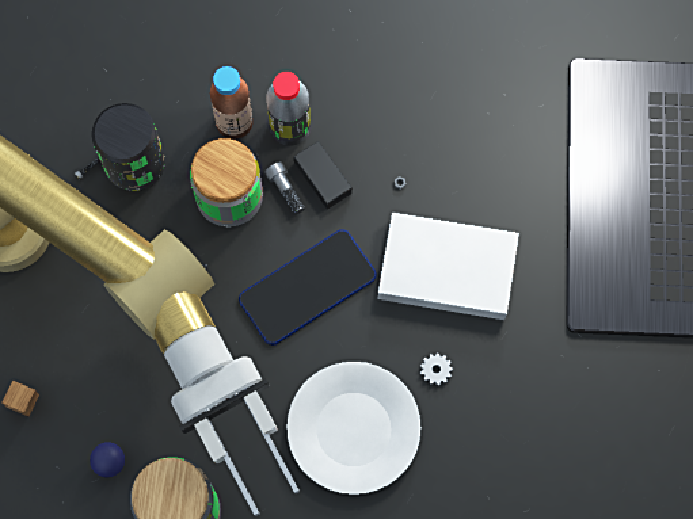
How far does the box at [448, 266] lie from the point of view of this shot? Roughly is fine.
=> 1.9 meters
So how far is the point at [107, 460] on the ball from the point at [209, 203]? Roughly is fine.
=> 0.3 meters
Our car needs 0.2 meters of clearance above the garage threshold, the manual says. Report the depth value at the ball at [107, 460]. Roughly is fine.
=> 1.8 meters
